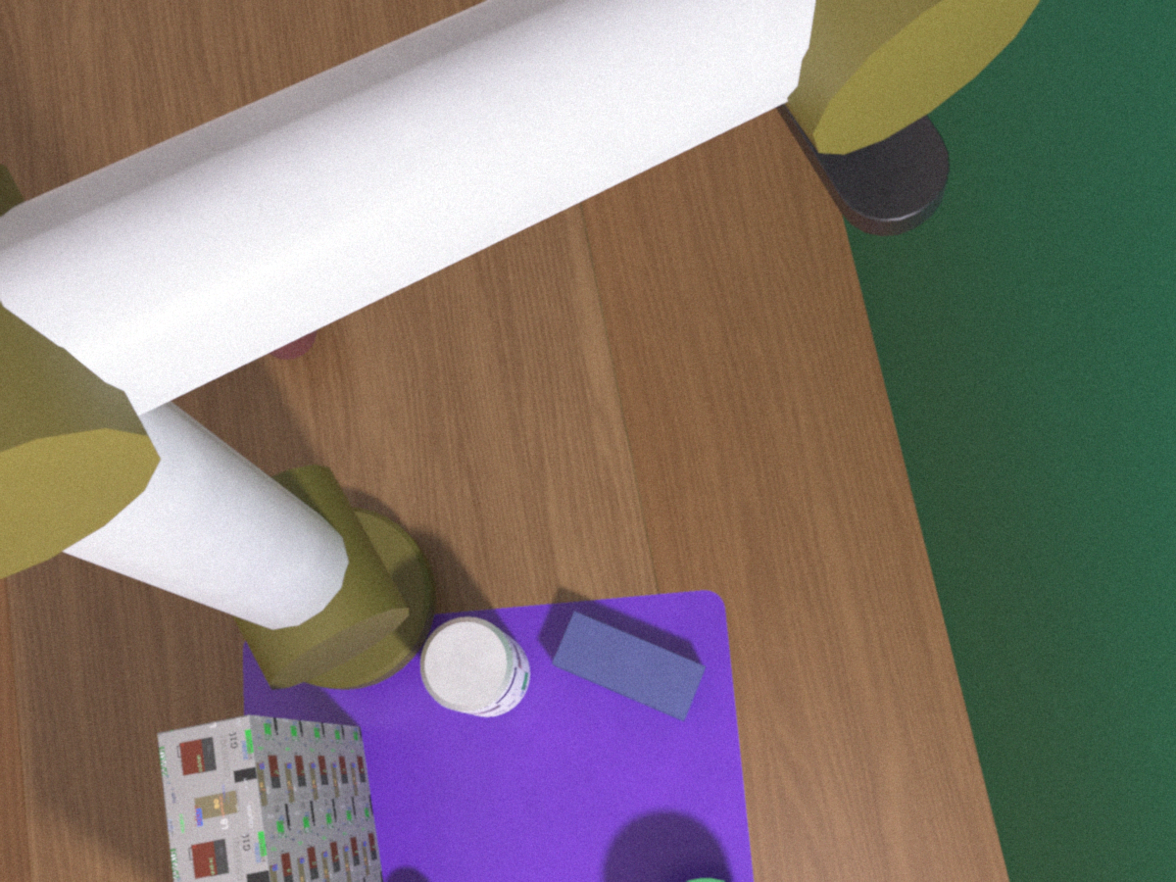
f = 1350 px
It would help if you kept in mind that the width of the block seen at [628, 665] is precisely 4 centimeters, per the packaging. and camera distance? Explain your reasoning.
Real span: about 4.0 cm (given)
Opposite edges: (617, 693), (640, 639)
Apparent span = sqrt((640 - 617)^2 + (693 - 639)^2) = 59 px
Depth = focal length * real span / apparent span = 1350 * 4.0 / 59 = 91.5 cm
